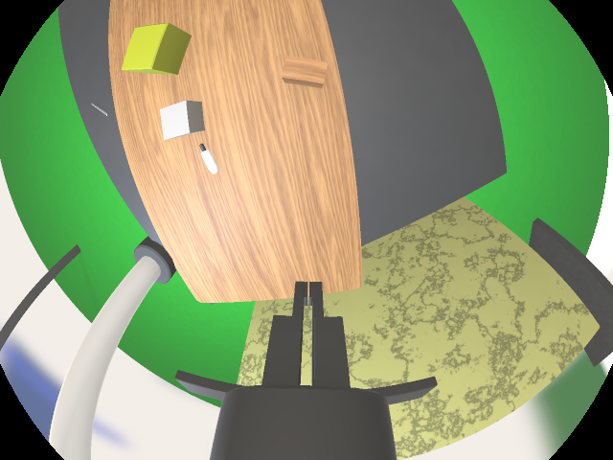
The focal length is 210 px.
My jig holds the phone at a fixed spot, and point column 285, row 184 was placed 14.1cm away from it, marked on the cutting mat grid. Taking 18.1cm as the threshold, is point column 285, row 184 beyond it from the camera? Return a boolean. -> false
